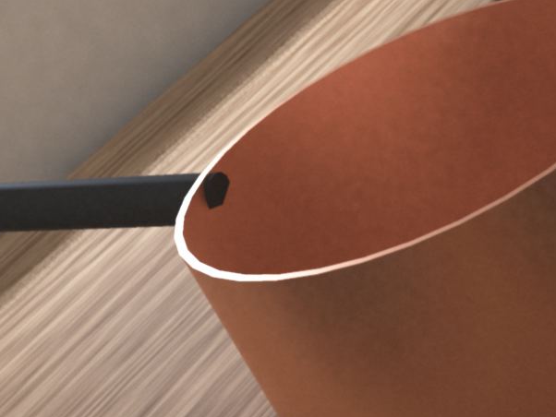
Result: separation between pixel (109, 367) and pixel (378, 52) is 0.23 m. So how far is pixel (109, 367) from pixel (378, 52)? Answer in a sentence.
No need to estimate: it's 0.23 m.

